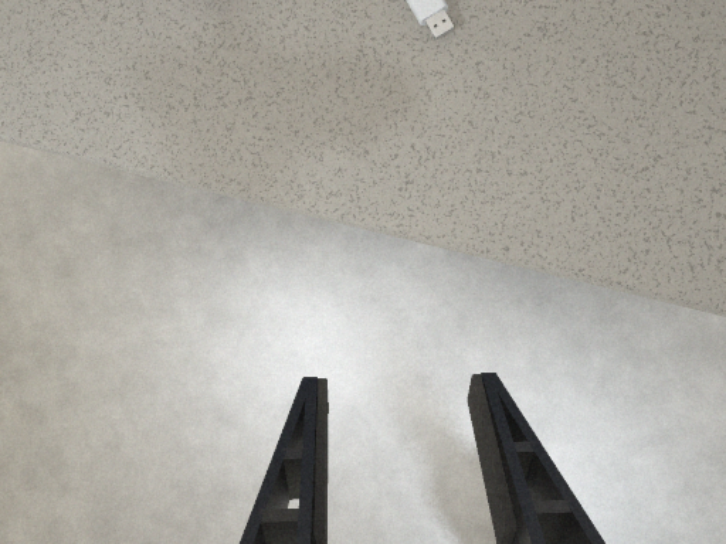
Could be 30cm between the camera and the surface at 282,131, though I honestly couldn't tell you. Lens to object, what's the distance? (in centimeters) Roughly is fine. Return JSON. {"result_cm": 35}
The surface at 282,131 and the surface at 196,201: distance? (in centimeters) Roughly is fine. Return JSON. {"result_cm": 70}
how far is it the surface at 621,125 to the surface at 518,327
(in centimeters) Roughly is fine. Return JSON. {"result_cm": 63}
